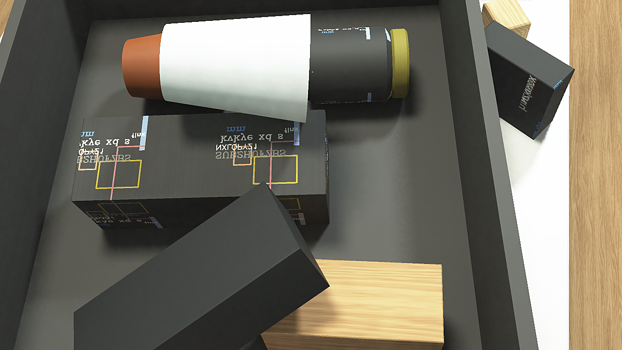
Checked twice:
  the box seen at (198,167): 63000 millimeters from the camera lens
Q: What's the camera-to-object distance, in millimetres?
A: I think there's been a mix-up: it looks like 521 millimeters, not 63000 millimeters.
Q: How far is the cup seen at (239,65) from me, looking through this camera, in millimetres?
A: 472 millimeters
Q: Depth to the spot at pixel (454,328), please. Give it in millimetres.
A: 515 millimeters
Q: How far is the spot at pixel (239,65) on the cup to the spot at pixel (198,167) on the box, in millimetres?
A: 96 millimeters
